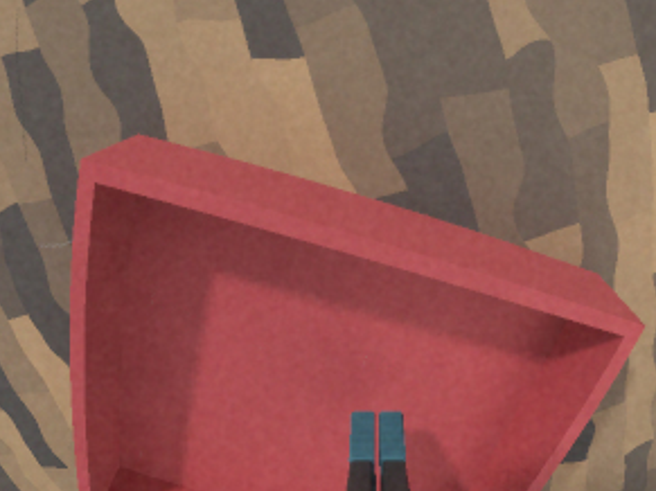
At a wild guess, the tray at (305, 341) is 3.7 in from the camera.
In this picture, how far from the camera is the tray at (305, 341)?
The camera is 5 in from the tray at (305, 341).
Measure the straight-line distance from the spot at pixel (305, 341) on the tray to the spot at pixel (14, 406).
Just about 4.3 in.
